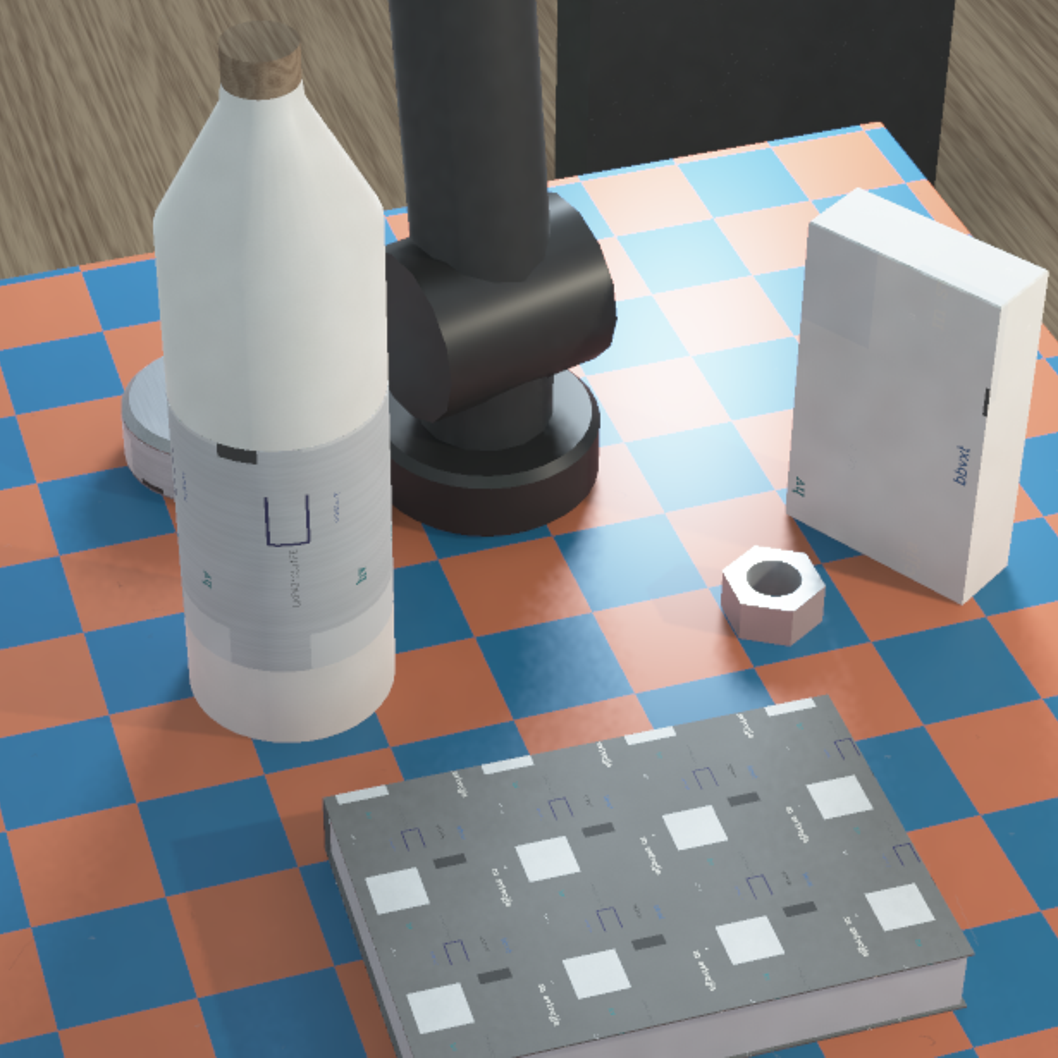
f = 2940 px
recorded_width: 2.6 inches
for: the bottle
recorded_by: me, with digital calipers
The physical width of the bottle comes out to 2.6 inches.
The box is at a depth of 37.9 inches.
